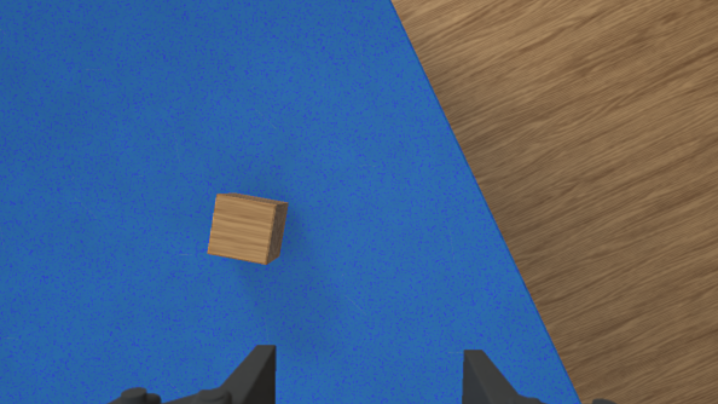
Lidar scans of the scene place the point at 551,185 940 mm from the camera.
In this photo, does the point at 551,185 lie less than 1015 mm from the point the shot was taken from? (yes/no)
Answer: yes
